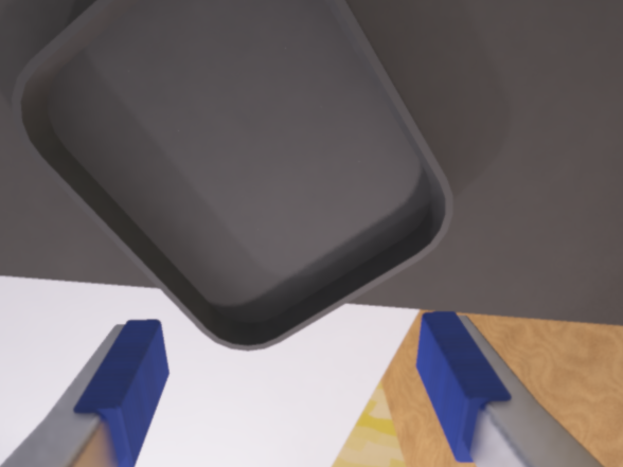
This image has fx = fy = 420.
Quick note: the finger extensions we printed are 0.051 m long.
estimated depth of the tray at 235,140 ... 0.314 m.
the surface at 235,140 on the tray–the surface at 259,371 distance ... 0.223 m.
